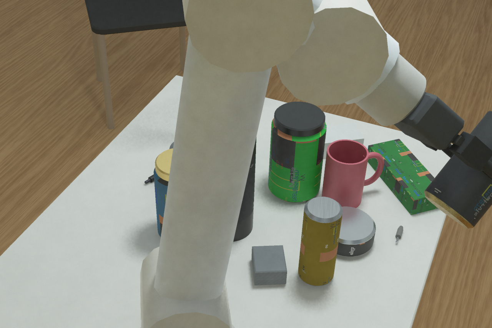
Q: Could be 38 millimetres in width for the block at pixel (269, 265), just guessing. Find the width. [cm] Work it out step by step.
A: Distance from the camera ≈ 105.8 cm
Edges: (252, 265), (285, 264)
Size in pixels = √((285 − 252)² + (265 − 264)²) = 33 px
Focal length ≈ 730 px
Physical size = distance from the camera × size in pixels ÷ focal length = 105.8 × 33 ÷ 730 = 4.8 cm
